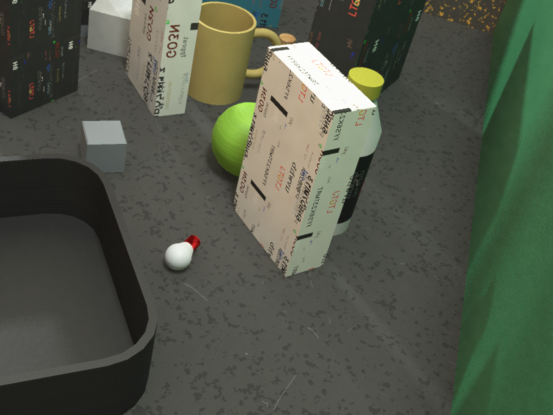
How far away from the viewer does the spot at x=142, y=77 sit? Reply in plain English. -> I'd say 32.6 in.
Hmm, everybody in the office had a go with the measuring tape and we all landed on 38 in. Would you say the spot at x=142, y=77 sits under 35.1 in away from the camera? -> no
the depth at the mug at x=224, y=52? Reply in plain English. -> It's 37.5 in away.
